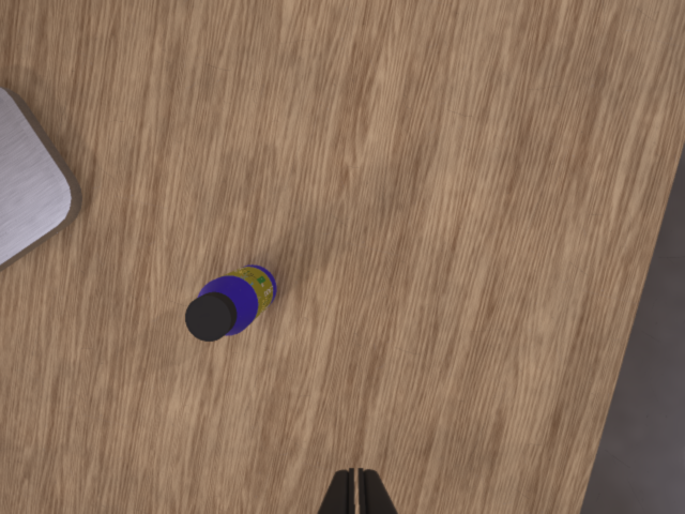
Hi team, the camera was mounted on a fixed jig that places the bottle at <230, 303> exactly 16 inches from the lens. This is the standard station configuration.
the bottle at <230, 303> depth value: 16 inches
